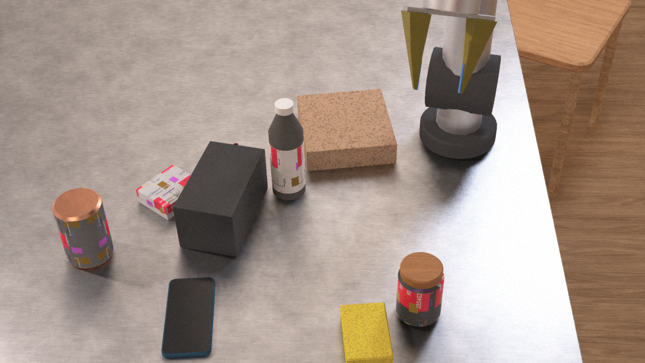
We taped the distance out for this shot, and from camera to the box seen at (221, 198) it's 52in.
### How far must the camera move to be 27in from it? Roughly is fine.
25in.

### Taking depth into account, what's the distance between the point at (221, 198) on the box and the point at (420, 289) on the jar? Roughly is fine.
About 13in.

